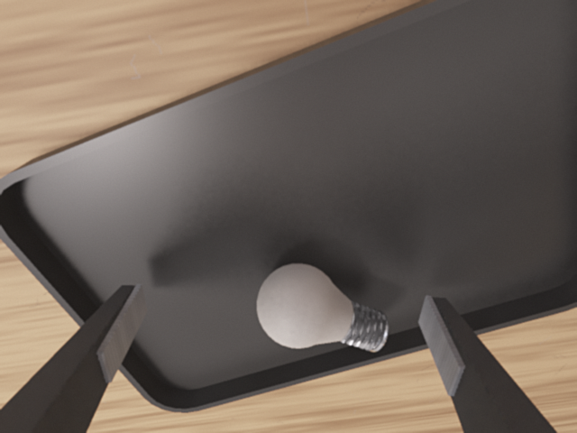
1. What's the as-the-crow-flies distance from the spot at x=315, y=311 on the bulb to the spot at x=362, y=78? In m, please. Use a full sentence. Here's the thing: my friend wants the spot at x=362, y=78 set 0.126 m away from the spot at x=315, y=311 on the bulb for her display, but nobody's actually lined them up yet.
From the spot at x=315, y=311 on the bulb to the spot at x=362, y=78 it is 0.066 m.
